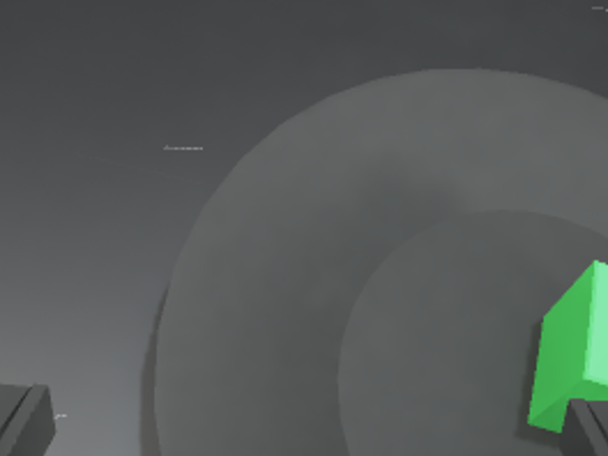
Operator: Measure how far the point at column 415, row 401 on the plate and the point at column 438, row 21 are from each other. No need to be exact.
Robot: 15 cm
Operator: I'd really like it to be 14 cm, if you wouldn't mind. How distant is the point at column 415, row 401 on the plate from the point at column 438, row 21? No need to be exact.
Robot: 15 cm
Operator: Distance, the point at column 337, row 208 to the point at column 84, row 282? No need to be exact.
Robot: 7 cm
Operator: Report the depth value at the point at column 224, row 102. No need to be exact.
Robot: 24 cm
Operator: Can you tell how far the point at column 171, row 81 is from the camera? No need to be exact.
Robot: 24 cm
